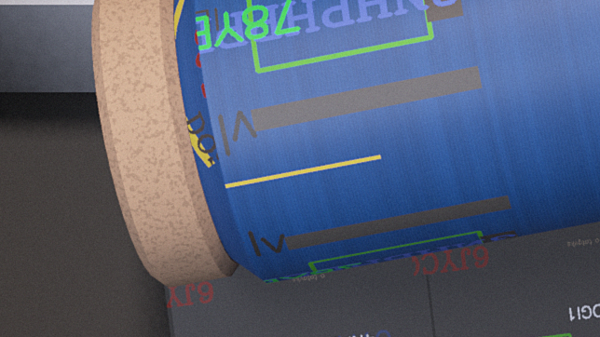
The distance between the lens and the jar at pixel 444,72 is 58.1 centimetres.
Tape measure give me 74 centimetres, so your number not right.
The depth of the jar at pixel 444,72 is 74 centimetres.
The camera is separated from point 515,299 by 83.7 centimetres.
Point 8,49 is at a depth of 95.8 centimetres.
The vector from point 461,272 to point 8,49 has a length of 18.2 centimetres.
